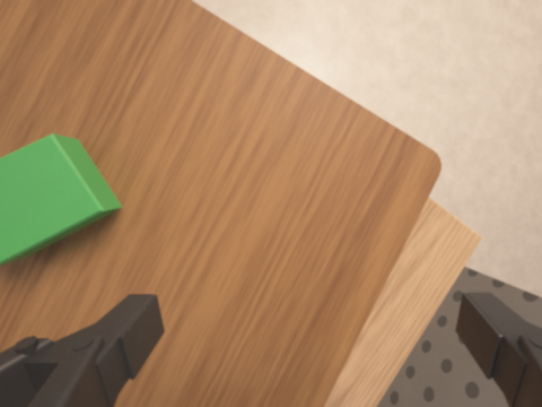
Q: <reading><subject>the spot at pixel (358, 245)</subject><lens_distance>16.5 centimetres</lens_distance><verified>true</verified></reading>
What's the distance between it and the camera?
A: 16.5 centimetres
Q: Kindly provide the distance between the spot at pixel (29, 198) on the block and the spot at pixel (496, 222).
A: 102.7 centimetres
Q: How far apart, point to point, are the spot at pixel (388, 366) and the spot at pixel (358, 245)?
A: 8.4 centimetres
